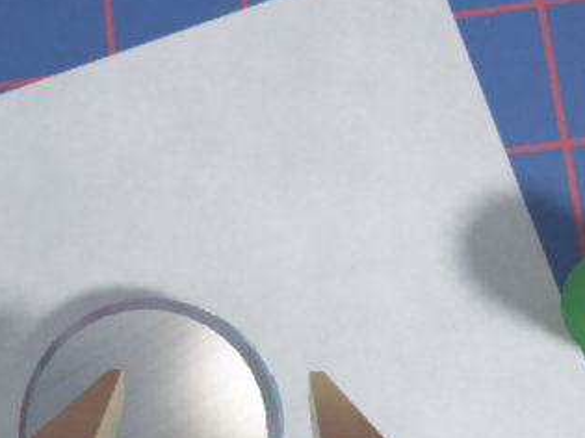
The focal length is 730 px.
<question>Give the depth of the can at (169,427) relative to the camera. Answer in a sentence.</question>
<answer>The z-distance from the camera to the can at (169,427) is 8.7 inches.</answer>
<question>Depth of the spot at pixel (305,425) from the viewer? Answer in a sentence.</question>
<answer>Seen from the camera, the spot at pixel (305,425) lies at a depth of 10 inches.</answer>
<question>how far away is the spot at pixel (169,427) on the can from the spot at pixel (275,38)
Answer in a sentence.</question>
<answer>A string stretched from the spot at pixel (169,427) on the can to the spot at pixel (275,38) would measure 5.9 inches.</answer>
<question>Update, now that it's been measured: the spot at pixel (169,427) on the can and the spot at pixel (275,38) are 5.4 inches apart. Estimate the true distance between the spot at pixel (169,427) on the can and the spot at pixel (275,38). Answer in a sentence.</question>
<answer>The segment joining the spot at pixel (169,427) on the can and the spot at pixel (275,38) has a length of 5.4 inches.</answer>
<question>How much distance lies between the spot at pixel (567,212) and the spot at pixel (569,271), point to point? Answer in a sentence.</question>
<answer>A string stretched from the spot at pixel (567,212) to the spot at pixel (569,271) would measure 0.8 inches.</answer>
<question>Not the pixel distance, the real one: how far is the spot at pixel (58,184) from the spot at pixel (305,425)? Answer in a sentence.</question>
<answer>The 3D distance between the spot at pixel (58,184) and the spot at pixel (305,425) comes to 4.7 inches.</answer>
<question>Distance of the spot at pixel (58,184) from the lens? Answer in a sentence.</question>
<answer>The spot at pixel (58,184) sits 9.9 inches from the camera.</answer>
